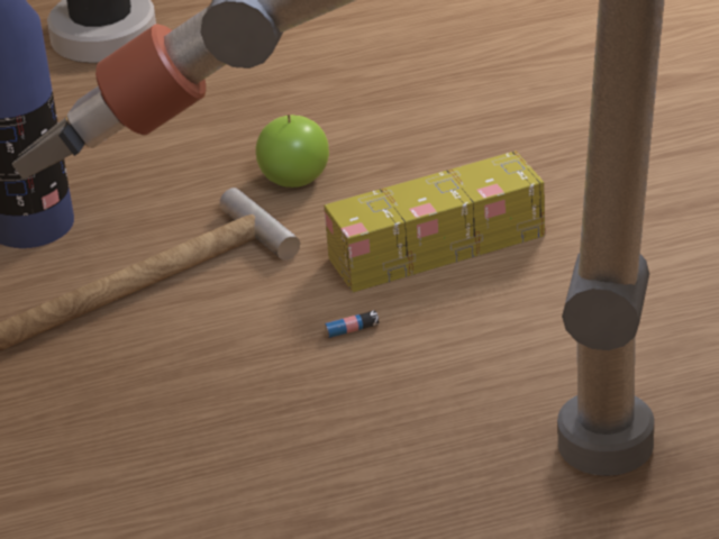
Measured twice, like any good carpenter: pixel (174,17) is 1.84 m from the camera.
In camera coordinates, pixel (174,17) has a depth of 1.84 m.
